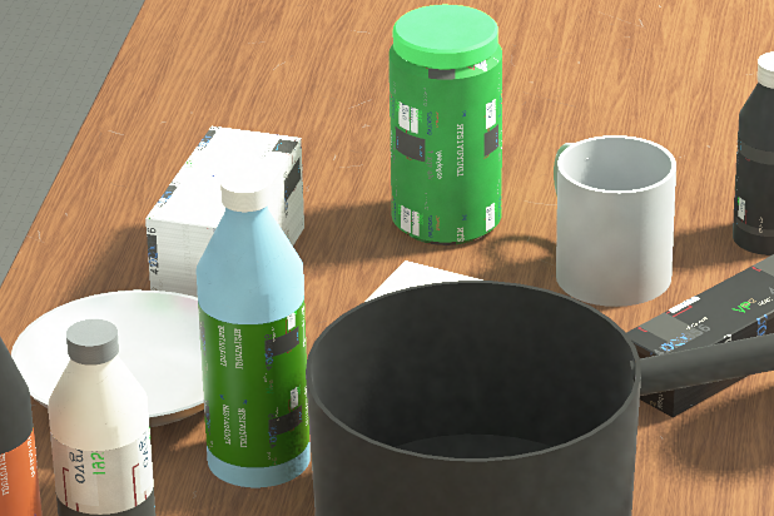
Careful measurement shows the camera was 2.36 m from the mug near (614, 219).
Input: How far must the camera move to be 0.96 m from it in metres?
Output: 1.4 m
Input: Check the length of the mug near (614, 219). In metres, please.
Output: 0.13 m
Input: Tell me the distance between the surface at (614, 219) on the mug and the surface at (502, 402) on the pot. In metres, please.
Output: 0.21 m
